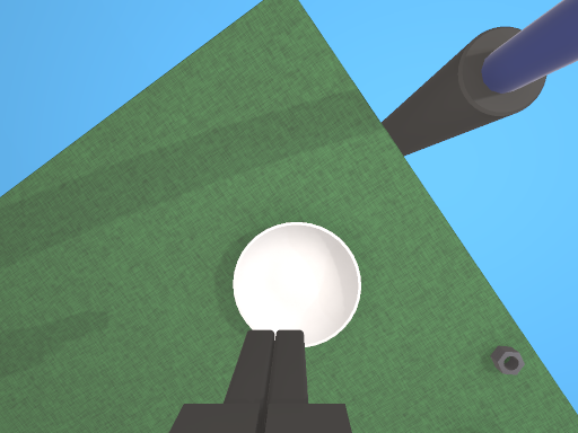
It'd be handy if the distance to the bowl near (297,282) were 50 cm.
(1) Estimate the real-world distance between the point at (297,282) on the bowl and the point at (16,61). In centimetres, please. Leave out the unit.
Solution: 128.5
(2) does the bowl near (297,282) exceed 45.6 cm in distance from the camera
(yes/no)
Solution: no
